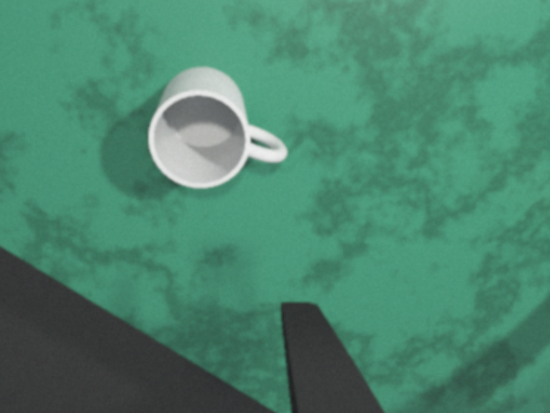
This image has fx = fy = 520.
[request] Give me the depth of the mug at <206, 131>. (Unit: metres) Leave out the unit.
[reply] 0.47
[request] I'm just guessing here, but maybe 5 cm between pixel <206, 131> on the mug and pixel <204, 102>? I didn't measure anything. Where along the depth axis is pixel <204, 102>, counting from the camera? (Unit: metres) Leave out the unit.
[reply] 0.459
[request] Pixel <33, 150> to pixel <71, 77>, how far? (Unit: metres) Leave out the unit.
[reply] 0.077
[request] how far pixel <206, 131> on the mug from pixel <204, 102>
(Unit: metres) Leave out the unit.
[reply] 0.026
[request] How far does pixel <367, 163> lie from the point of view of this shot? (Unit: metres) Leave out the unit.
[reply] 0.504
